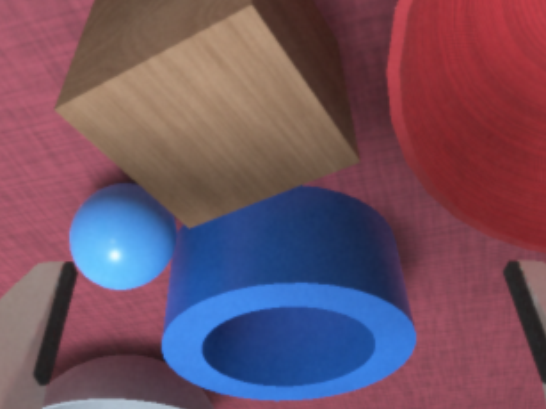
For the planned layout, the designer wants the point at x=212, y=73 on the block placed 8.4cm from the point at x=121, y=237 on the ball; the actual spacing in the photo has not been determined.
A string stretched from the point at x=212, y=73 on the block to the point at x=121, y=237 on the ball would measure 10.5cm.
